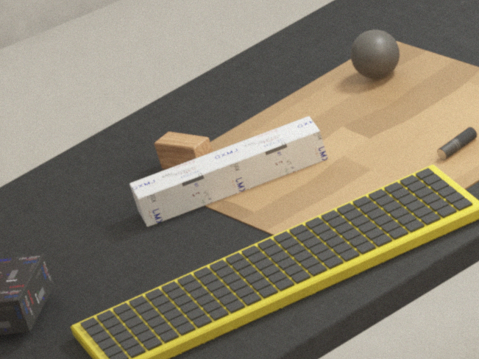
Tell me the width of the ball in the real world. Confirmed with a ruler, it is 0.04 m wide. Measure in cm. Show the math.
Actual size ≈ 4.0 cm (your figure)
No estimate is needed, so the answer is 4.0 cm.
